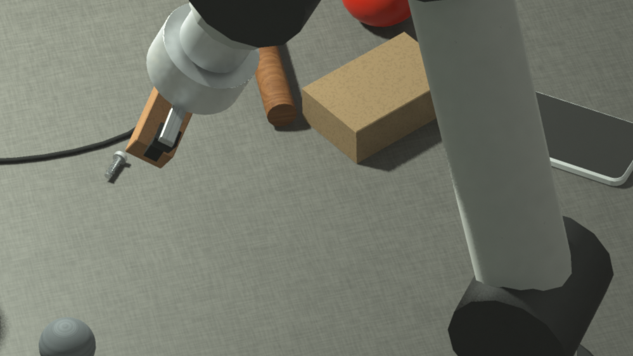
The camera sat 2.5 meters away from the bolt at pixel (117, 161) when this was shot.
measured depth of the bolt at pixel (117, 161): 2.5 meters
